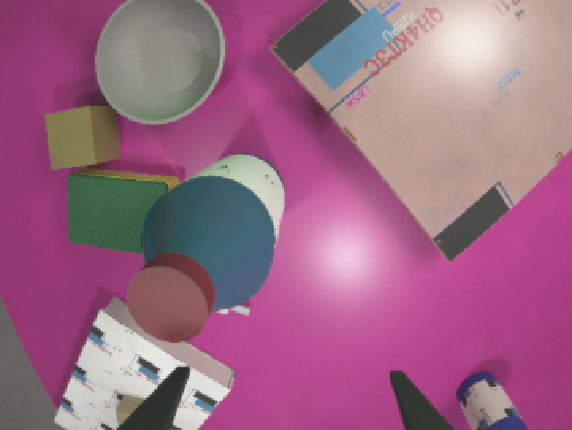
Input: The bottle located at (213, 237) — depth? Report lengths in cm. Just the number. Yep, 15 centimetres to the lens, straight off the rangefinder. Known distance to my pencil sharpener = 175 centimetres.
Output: 15
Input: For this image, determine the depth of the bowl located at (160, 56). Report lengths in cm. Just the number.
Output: 27
